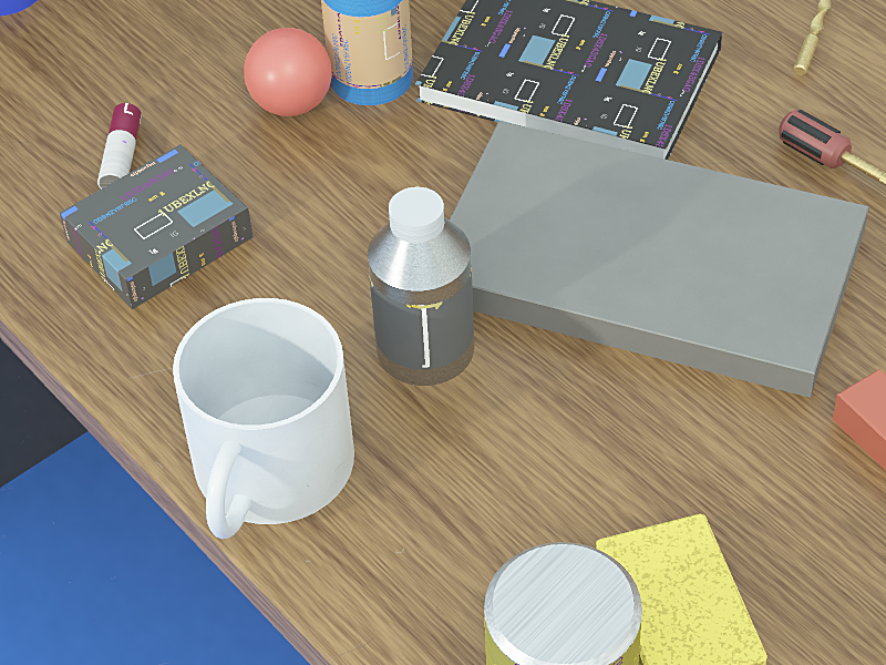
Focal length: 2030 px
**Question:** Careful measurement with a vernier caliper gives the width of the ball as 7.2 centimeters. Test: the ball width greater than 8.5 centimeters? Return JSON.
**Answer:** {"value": false}

